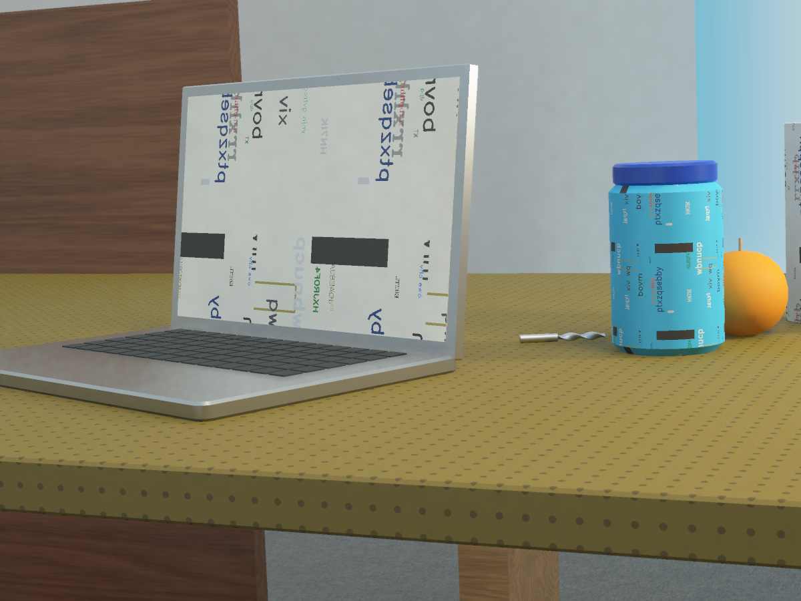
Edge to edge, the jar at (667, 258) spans 7.9 cm.
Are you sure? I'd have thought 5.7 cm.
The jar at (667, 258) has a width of 7.9 cm.
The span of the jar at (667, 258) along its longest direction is 13.6 cm.
